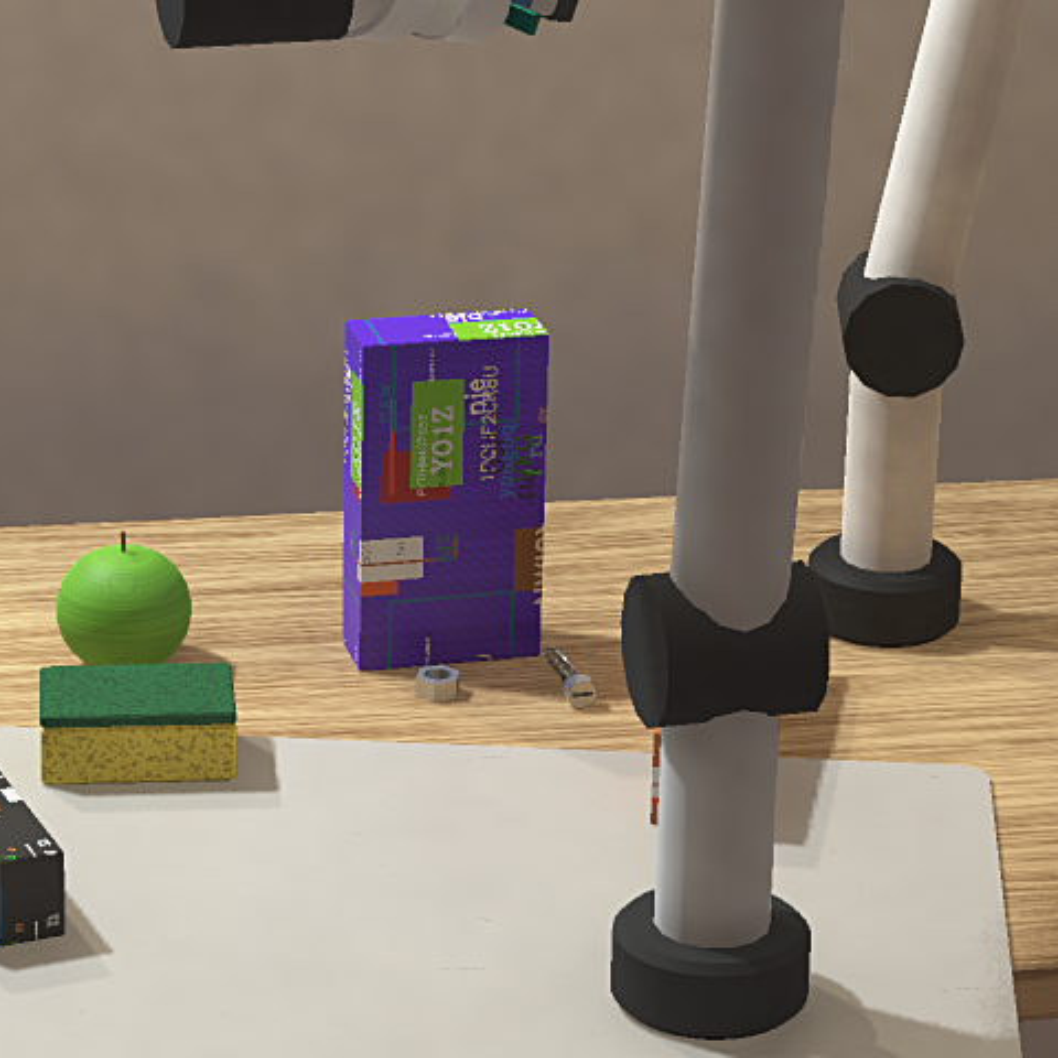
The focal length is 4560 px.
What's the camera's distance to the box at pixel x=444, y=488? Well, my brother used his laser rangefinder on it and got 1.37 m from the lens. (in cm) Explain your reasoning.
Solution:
Depth: about 137.0 cm (your figure)
So the depth is 137.0 cm.
